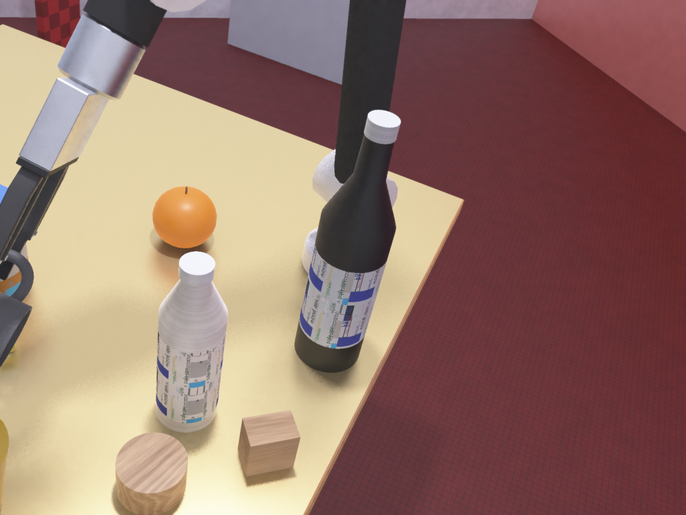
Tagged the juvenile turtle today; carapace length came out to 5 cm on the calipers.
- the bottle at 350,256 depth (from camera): 69 cm
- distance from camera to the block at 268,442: 65 cm
